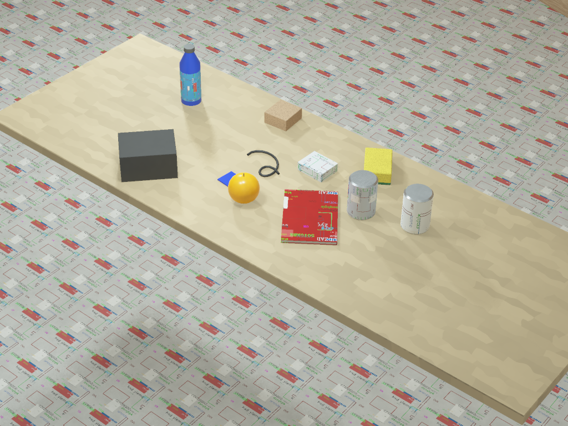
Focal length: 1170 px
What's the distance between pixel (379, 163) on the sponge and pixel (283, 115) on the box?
0.34 m
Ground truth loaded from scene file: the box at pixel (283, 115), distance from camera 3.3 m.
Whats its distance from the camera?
3.3 m
